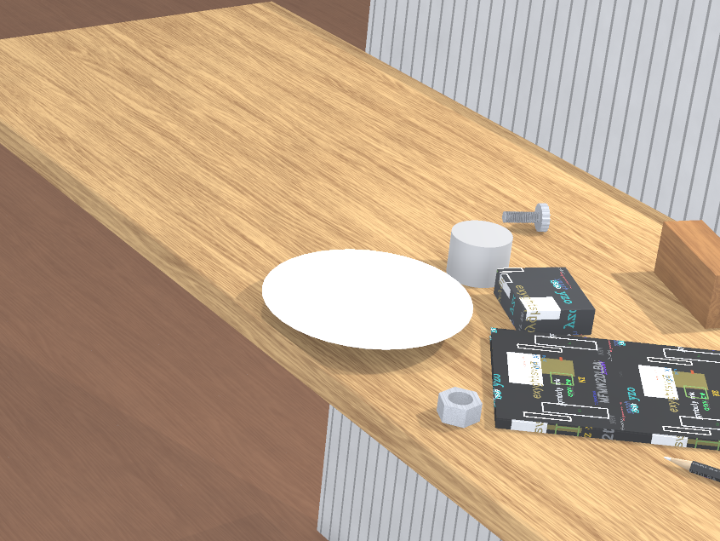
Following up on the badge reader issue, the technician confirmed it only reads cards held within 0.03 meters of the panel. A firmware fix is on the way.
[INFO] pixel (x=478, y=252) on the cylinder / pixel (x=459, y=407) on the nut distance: 0.25 meters
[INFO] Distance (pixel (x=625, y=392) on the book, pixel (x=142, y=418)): 1.76 meters
